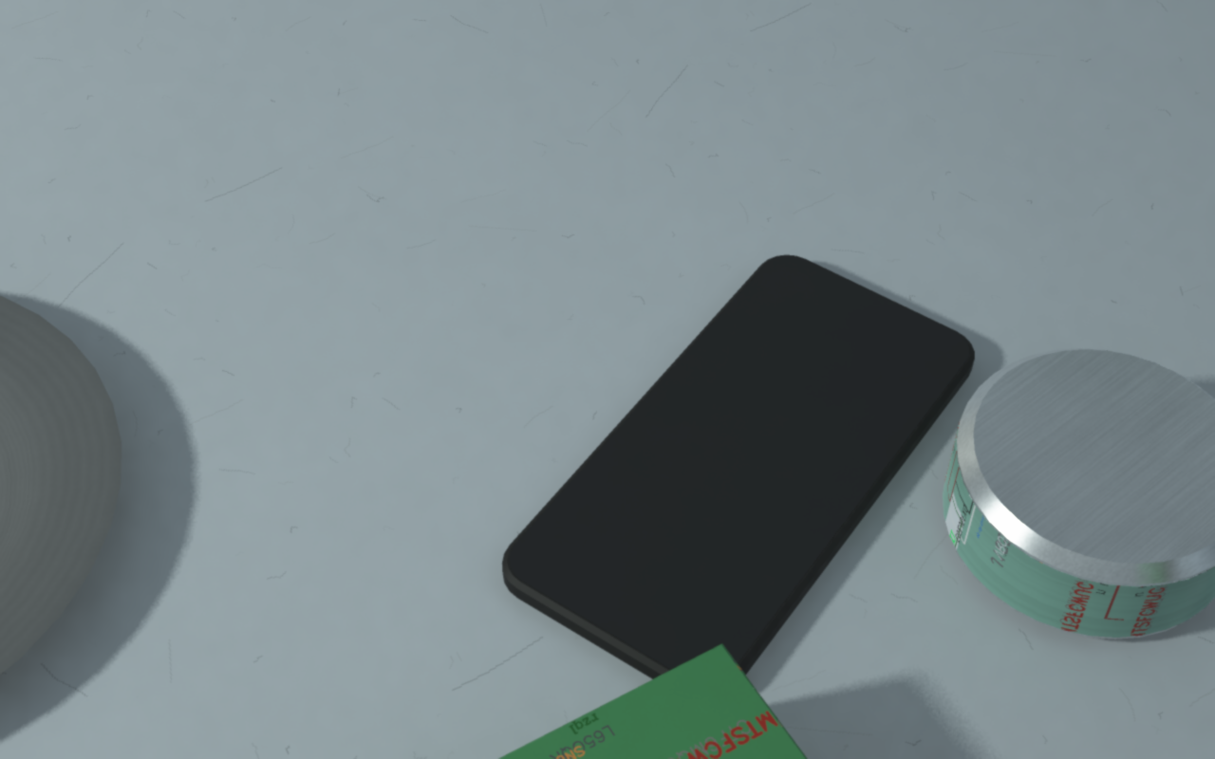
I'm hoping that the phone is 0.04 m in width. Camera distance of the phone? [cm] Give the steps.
Real size ≈ 7.8 cm
Edge pixels: (644, 394), (843, 543)
Size in pixels = sqrt((843 - 644)^2 + (543 - 394)^2) = 249 px
Focal length ≈ 1800 px
Distance = focal length * real size / size in pixels = 1800 * 7.8 / 249 = 56.4 cm
